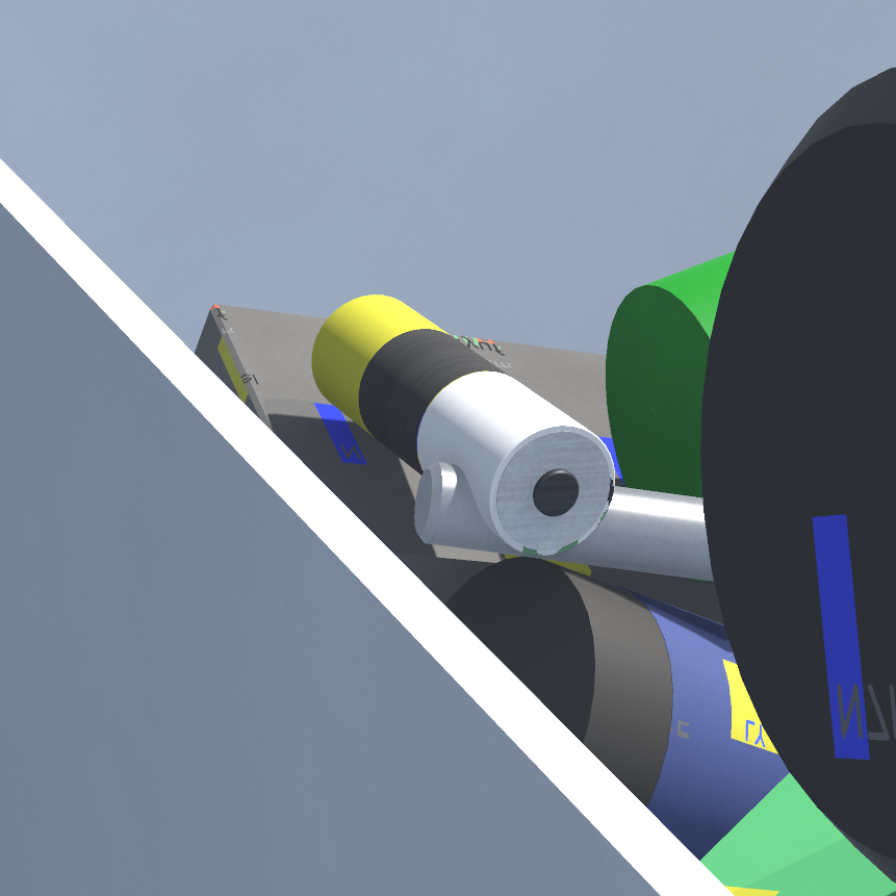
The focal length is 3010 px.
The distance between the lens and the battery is 45.7 cm.
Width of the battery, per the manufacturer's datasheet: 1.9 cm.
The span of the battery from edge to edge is 1.9 cm.
